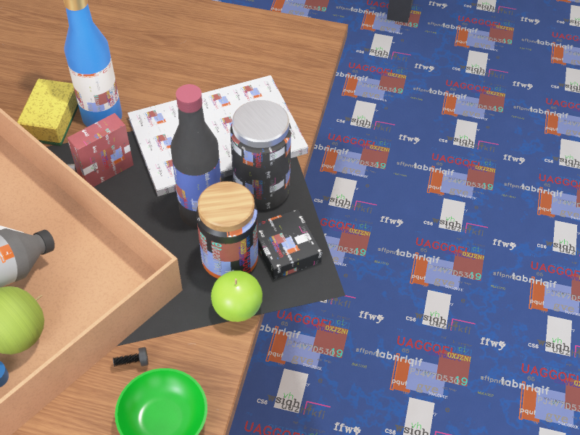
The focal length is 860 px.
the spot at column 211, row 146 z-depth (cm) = 106
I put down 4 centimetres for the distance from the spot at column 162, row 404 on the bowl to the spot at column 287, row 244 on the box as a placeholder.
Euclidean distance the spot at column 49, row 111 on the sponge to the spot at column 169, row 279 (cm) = 35
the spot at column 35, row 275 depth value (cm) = 112
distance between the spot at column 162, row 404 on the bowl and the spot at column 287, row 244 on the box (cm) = 26
